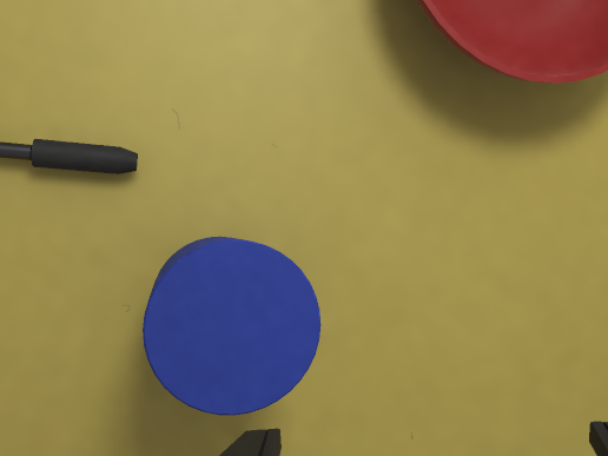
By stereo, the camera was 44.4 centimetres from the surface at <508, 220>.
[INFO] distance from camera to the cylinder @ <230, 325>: 29.7 centimetres
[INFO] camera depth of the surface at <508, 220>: 44.4 centimetres
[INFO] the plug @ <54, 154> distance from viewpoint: 37.5 centimetres
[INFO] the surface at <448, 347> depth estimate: 43.6 centimetres
